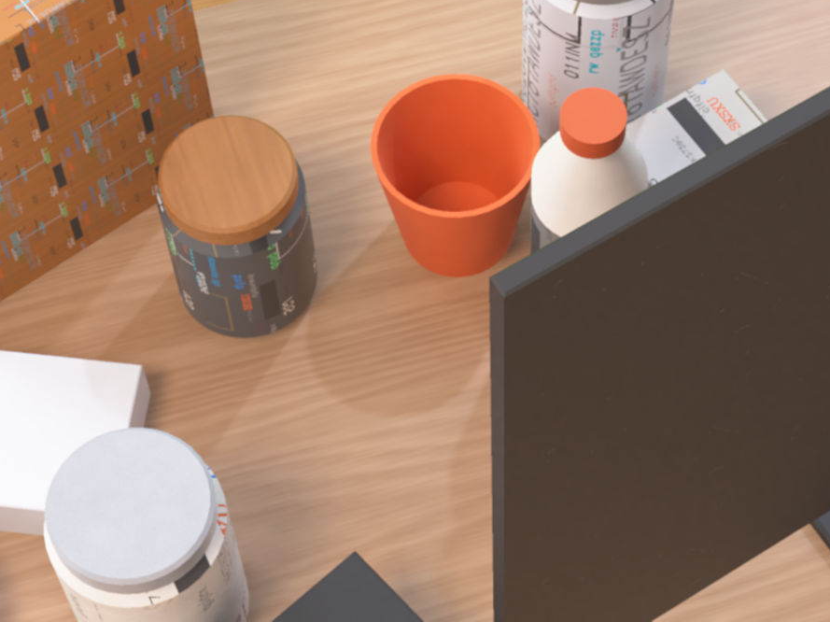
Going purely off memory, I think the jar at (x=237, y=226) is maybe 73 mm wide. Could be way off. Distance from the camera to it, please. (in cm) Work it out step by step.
True size ≈ 6.9 cm
Endpoints: (167, 244), (308, 208)
Size in pixels = √((308 - 167)² + (244 - 208)²) = 146 px
Focal length ≈ 2350 px
Distance = focal length · true size / size in pixels = 2350 · 6.9 / 146 = 111.1 cm
